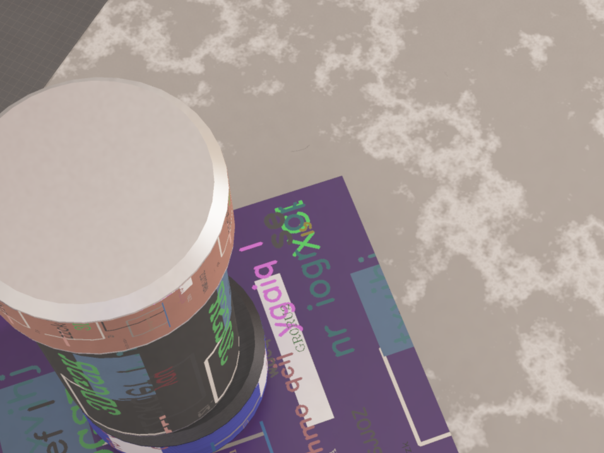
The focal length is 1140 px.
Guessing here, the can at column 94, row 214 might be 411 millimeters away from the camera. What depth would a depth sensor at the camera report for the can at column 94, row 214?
343 millimeters
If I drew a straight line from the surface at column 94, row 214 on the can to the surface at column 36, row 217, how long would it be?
17 millimeters
